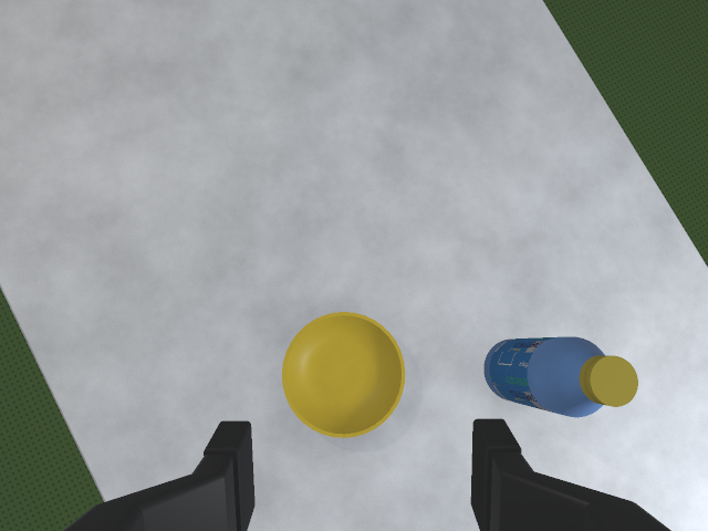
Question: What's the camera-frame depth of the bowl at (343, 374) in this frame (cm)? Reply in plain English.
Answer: I'd say 45.9 cm.

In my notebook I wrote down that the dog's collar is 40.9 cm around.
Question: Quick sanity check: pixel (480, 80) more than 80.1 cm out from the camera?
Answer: no

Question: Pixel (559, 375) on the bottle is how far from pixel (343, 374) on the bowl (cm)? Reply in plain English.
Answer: Estimated: 18 cm.

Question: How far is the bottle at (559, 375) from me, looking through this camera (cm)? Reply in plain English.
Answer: Maybe 35 cm.

